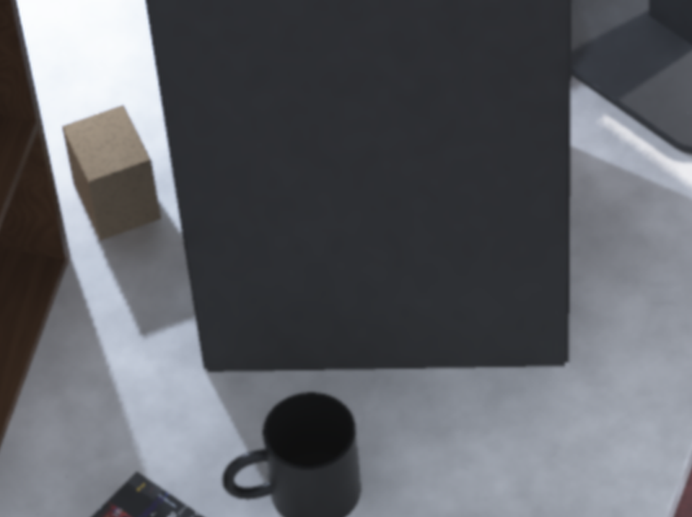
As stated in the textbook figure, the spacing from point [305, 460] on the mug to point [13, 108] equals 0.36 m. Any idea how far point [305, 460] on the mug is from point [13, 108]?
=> 0.36 m.
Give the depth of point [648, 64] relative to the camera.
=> About 2.66 m.
